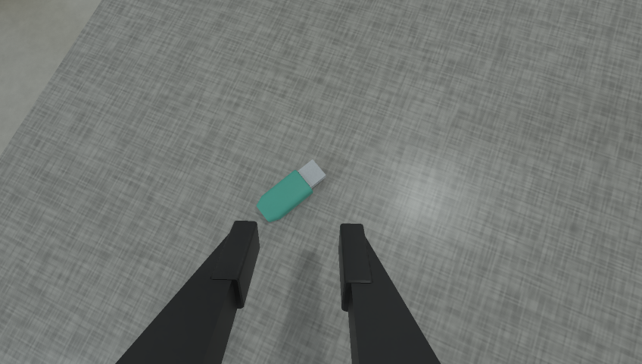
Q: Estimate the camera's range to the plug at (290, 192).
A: 170 mm
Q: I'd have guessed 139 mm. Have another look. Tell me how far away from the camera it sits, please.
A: 170 mm
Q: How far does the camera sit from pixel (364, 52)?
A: 199 mm
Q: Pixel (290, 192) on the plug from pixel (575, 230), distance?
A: 166 mm
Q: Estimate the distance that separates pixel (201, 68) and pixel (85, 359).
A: 194 mm
